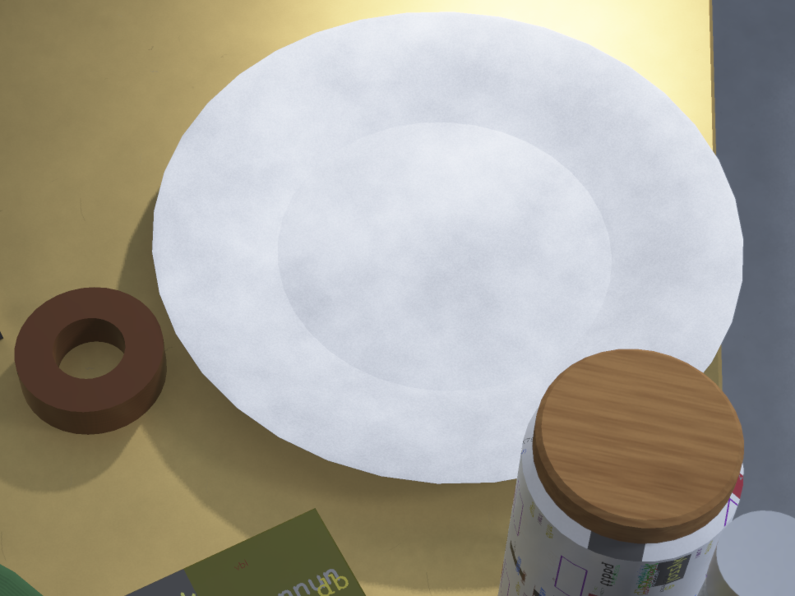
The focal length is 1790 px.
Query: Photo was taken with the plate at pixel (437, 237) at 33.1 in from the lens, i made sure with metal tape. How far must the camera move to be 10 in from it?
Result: 23.1 in.
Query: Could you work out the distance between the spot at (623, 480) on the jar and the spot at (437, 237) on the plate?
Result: Approximately 10.4 in.
